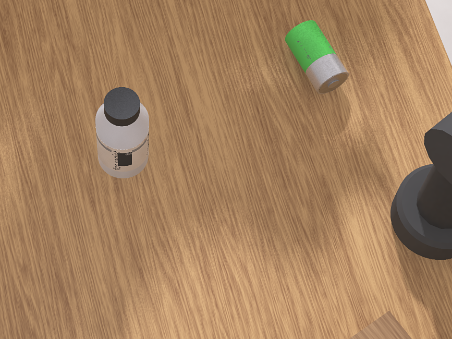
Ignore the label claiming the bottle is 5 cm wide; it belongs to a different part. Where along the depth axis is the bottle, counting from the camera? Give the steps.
True size ≈ 4.4 cm
Endpoints: (96, 132), (148, 132)
Size in pixels = 148 − 96 = 52 px
Focal length ≈ 1220 px
Depth = focal length × true size / size in pixels = 1220 × 4.4 / 52 = 103.2 cm
